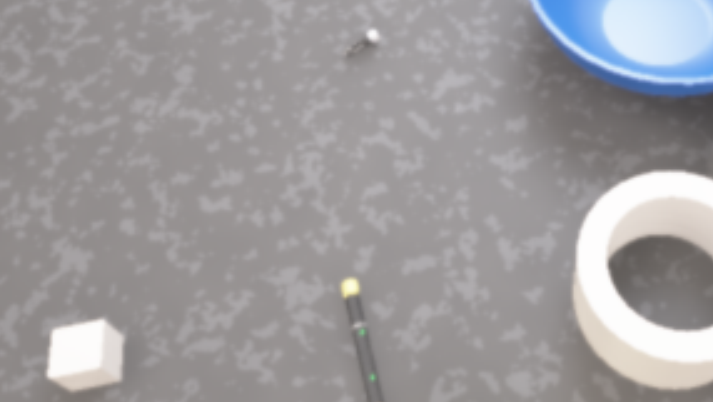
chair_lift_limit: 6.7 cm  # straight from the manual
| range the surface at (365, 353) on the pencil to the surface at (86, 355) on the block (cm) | 14 |
